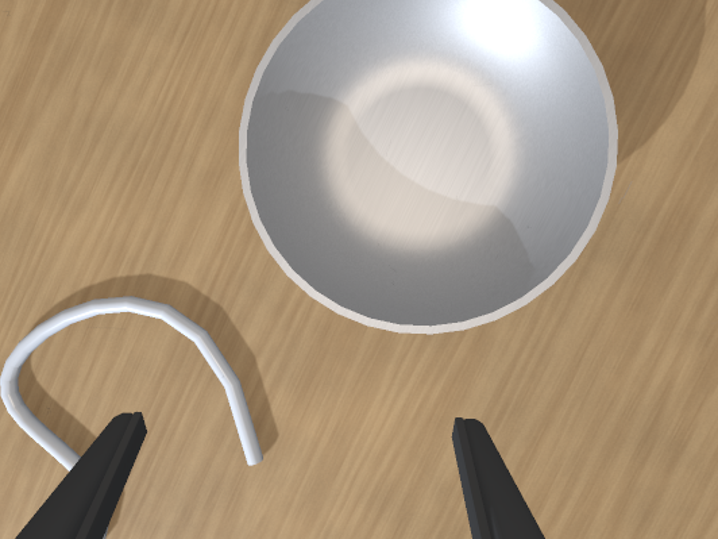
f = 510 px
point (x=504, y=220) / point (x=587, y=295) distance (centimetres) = 4.6
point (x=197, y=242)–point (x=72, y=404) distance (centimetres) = 9.4
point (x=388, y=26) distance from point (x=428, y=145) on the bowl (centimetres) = 4.8
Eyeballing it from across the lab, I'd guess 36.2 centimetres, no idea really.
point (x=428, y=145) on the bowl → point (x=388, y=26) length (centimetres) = 4.8
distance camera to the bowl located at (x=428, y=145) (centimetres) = 20.8
